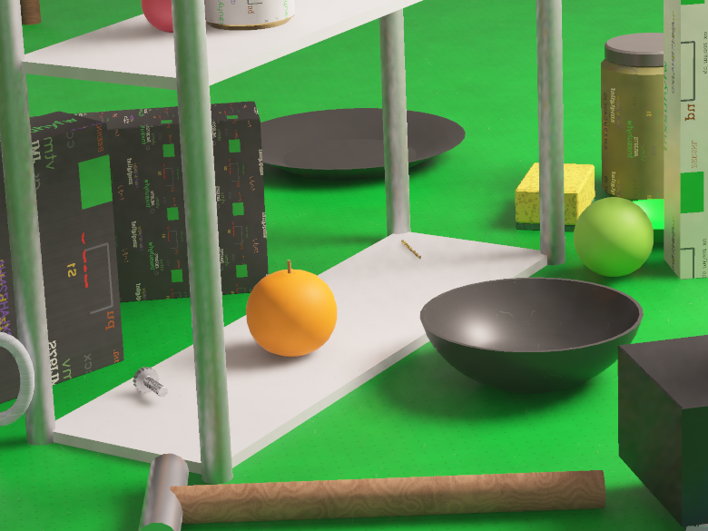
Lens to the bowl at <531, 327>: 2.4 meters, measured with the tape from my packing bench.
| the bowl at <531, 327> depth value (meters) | 2.4 |
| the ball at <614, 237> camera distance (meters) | 2.56 |
